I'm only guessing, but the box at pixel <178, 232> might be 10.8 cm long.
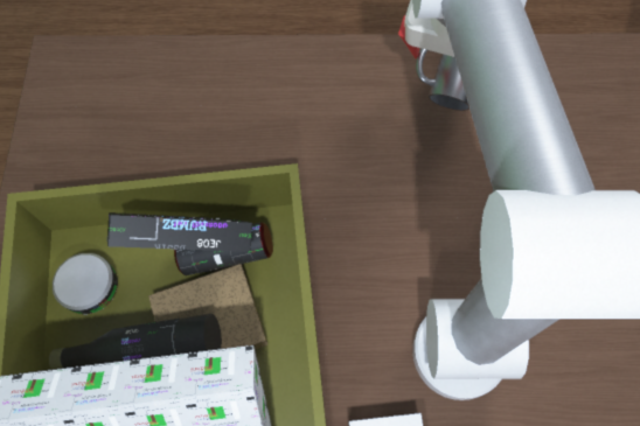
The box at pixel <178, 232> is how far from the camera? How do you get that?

Physical size ≈ 16.8 cm
Edge pixels: (107, 229), (250, 234)
Size in pixels = sqrt((250 - 107)^2 + (234 - 229)^2) = 143 px
Focal length ≈ 620 px
Depth = focal length * physical size / size in pixels = 620 * 16.8 / 143 = 72.8 cm
